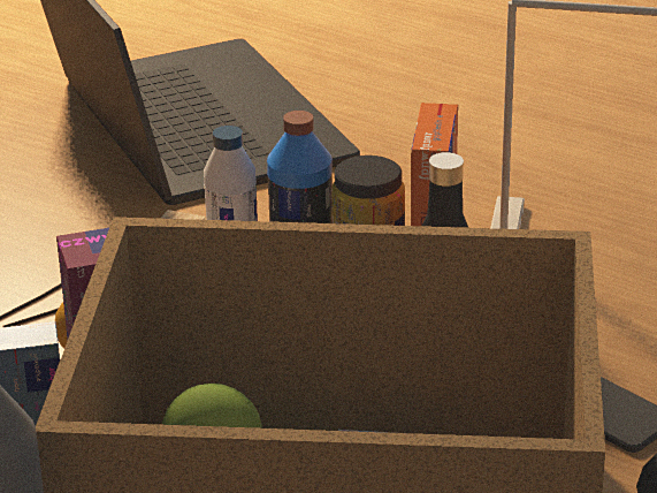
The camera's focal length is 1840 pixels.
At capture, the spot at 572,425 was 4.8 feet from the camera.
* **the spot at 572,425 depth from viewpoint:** 4.8 feet.
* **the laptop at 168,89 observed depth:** 7.3 feet.
